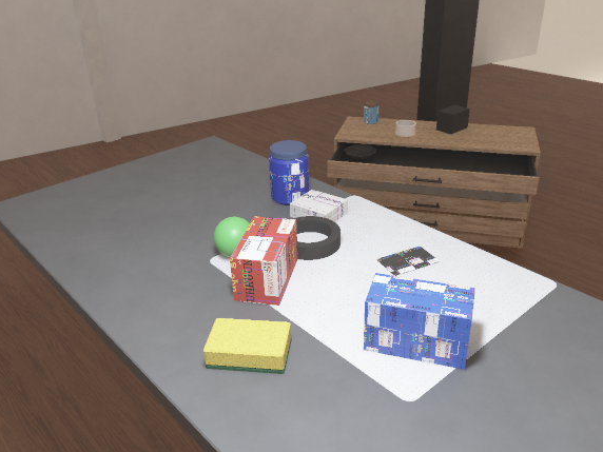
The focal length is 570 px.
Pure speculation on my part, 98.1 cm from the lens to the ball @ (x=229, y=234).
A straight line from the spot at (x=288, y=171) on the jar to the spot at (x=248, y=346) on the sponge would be 43.3 cm long.
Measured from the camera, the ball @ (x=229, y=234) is 89.4 cm away.
